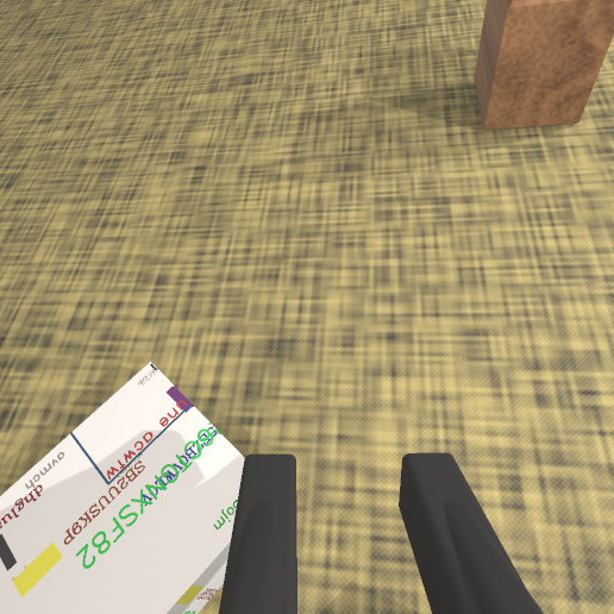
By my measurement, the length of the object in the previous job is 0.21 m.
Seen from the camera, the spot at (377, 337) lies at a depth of 0.159 m.
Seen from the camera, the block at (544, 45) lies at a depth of 0.174 m.
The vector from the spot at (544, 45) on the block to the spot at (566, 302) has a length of 0.098 m.
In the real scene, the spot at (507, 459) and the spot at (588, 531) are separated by 0.024 m, point to point.
